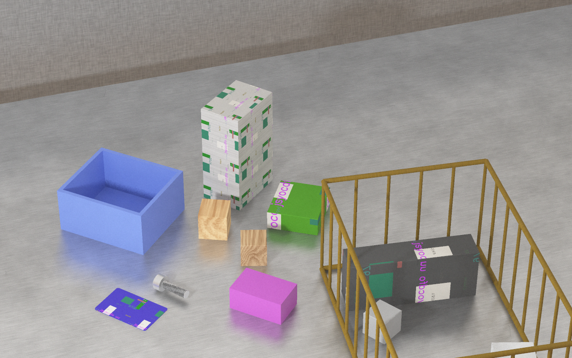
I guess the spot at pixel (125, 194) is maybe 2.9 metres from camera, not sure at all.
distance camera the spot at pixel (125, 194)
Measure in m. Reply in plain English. 2.32 m or so.
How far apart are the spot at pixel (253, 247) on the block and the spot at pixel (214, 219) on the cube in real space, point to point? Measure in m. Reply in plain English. About 0.08 m, straight-line.
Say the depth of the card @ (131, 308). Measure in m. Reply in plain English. Roughly 2.11 m from the viewpoint.
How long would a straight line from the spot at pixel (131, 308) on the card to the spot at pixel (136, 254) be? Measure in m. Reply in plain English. About 0.12 m, straight-line.
